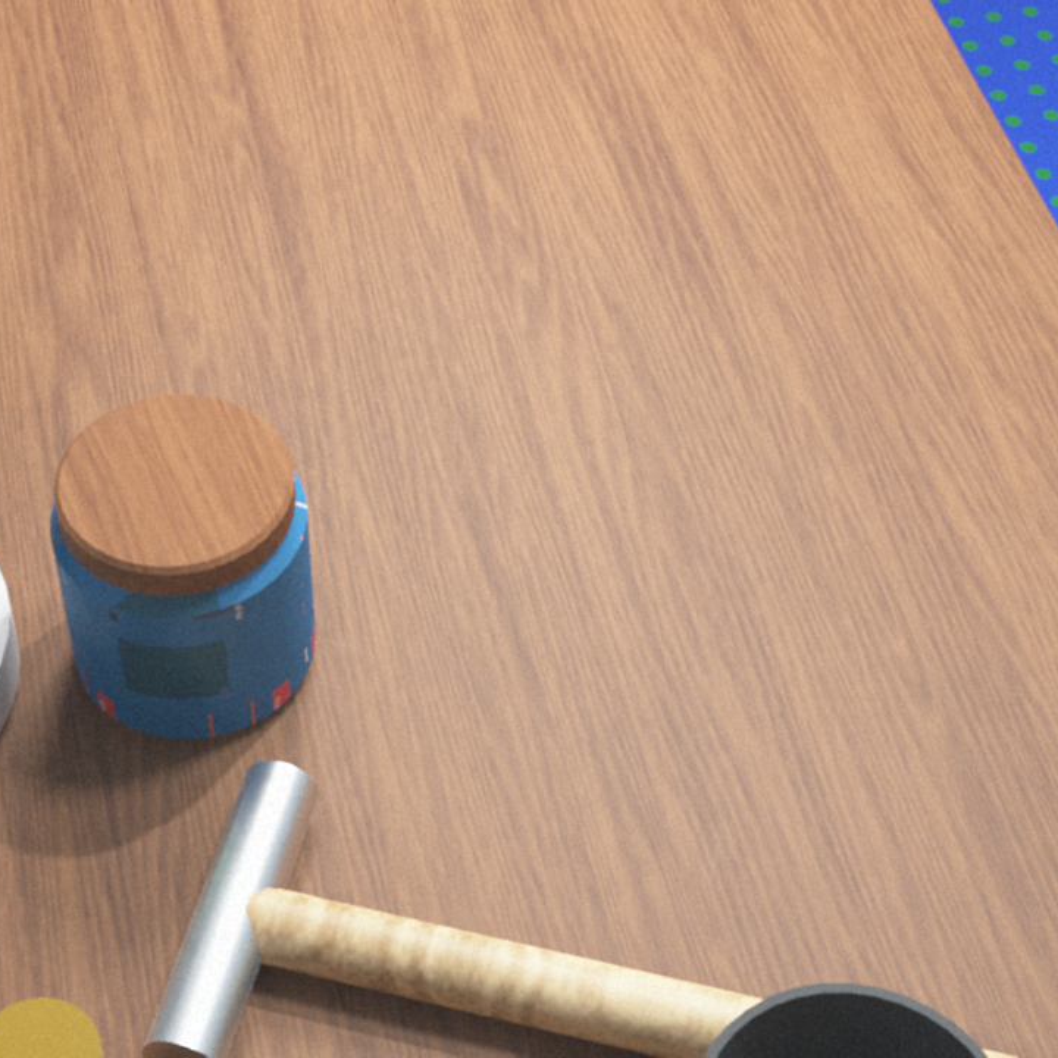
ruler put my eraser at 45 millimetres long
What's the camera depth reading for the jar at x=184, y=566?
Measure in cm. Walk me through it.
Real size ≈ 8.5 cm
Opposite edges: (62, 591), (309, 541)
Size in the image = √((309 - 62)² + (591 - 541)²) = 252 px
Focal length ≈ 2330 px
Depth = focal length · real size / size in the image = 2330 · 8.5 / 252 = 78.6 cm
